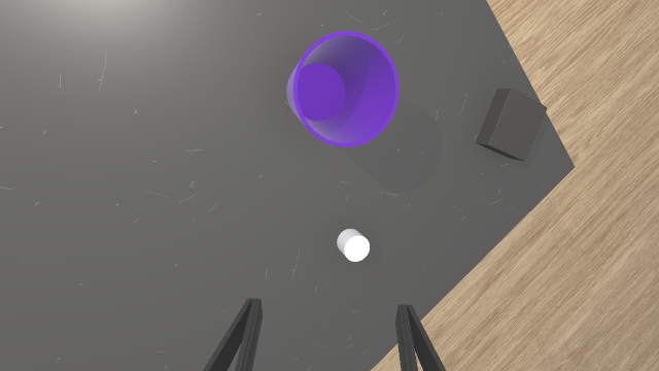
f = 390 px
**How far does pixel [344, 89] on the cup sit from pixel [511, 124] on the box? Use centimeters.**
18.3 cm

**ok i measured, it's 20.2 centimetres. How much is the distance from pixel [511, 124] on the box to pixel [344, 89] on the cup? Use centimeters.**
20.2 cm

